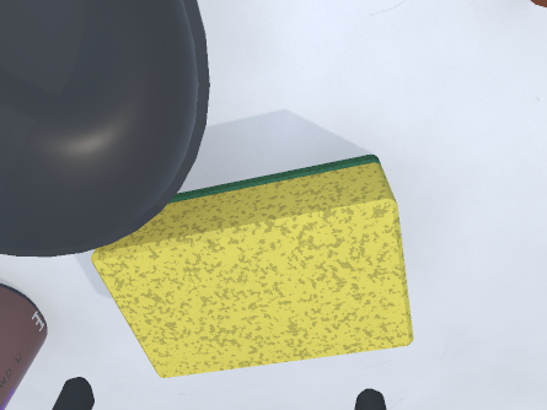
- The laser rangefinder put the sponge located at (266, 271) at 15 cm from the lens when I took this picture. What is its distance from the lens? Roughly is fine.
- 15 cm
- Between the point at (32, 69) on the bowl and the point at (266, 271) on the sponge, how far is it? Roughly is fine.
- 11 cm
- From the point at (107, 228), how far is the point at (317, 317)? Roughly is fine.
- 8 cm
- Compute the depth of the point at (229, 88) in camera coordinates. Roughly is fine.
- 15 cm
